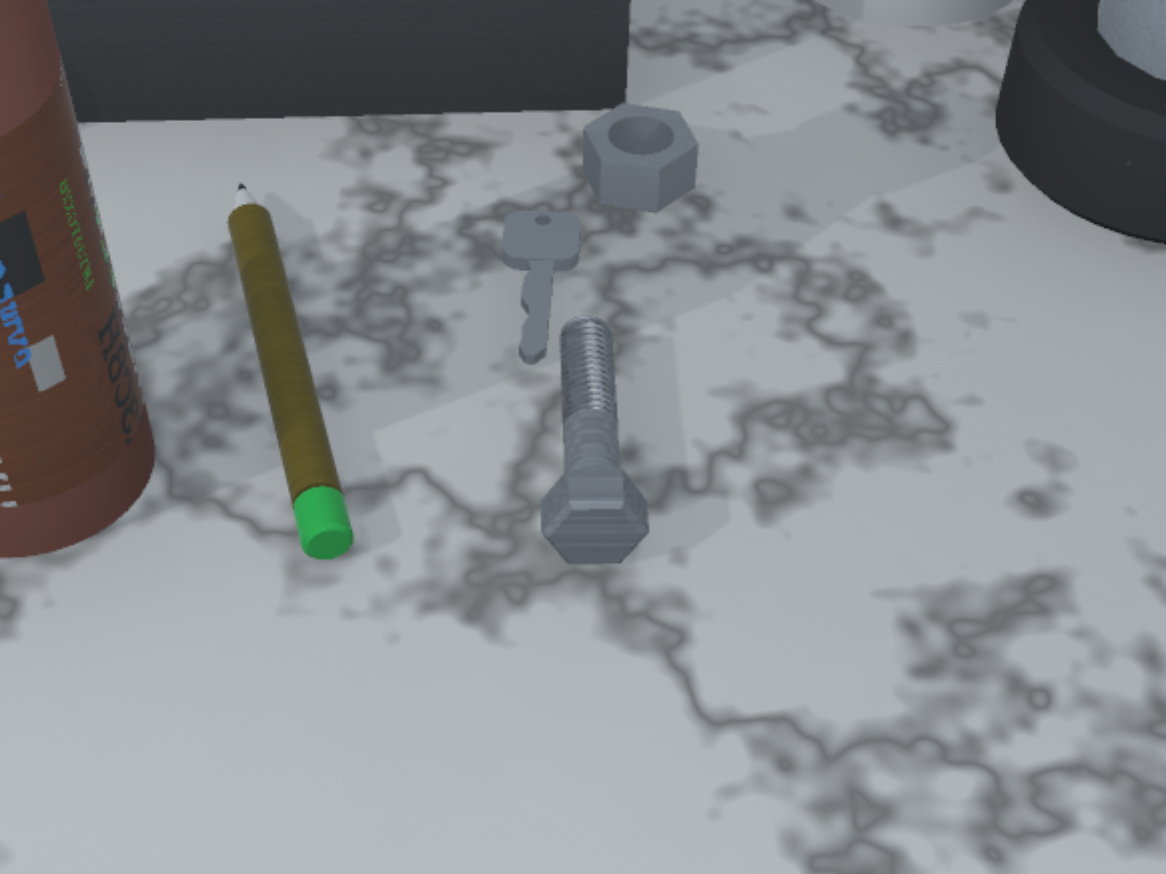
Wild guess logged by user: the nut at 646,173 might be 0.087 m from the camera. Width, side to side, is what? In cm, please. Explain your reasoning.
Depth ~ 40.8 cm
Edge pixels: (584, 150), (695, 166)
Size in the image = sqrt((695 - 584)**2 + (166 - 150)**2) = 112 px
Focal length ~ 1640 px
Real size = depth * size in the image / focal length = 40.8 * 112 / 1640 = 2.8 cm
